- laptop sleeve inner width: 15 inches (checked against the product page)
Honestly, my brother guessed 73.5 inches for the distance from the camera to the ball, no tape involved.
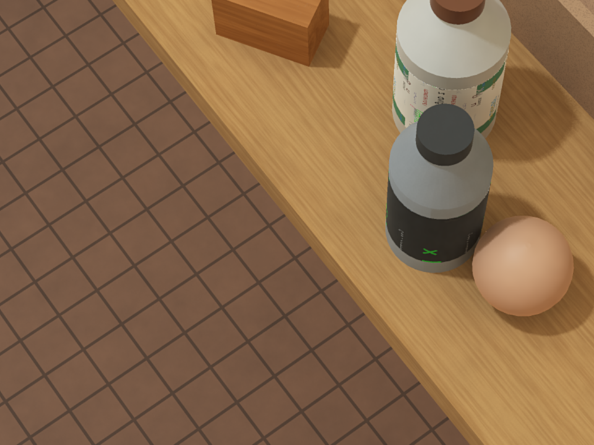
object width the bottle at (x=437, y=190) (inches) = 2.1
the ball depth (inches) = 34
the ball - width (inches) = 2.2
